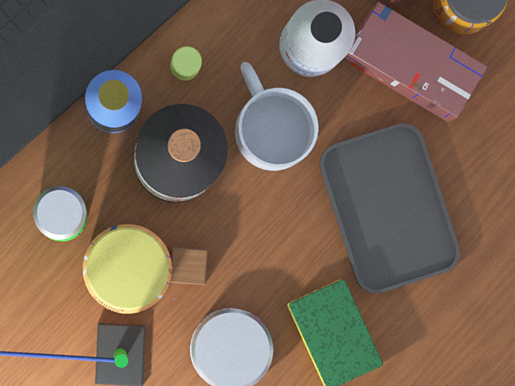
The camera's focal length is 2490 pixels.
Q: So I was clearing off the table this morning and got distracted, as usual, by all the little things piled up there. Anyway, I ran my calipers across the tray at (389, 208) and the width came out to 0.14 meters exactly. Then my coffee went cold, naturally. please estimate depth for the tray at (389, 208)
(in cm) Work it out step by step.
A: True span ≈ 14.0 cm (your figure)
Opposite edges: (337, 225), (440, 192)
Span in the image = √((440 - 337)² + (225 - 192)²) = 108 px
Depth = focal length × true span / span in the image = 2490 × 14.0 / 108 = 322.8 cm
